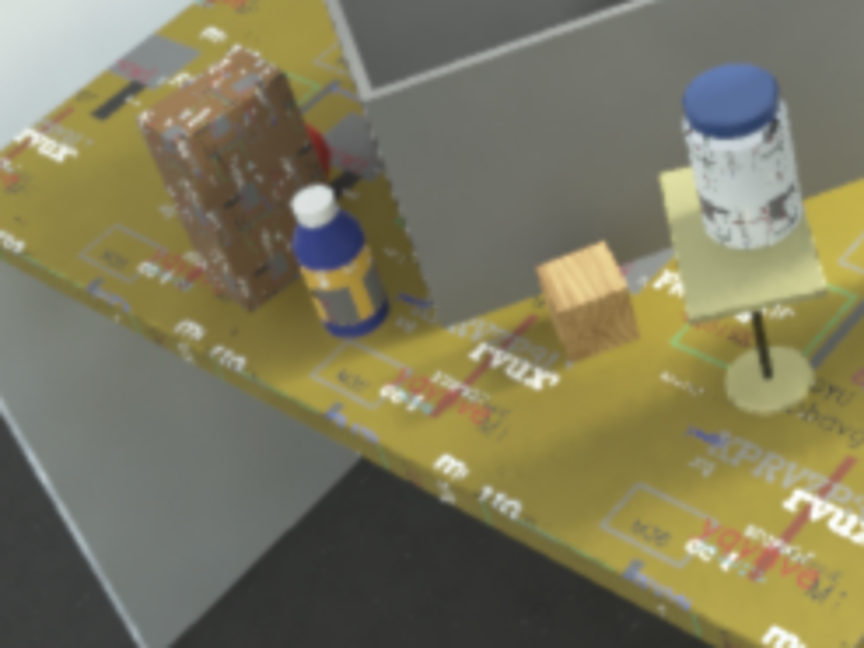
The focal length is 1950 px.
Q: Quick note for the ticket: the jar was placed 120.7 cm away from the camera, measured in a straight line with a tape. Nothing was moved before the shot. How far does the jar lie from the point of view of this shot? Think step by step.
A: Depth ~ 120.7 cm (your figure)
There's nothing to calculate: the depth is 120.7 cm.
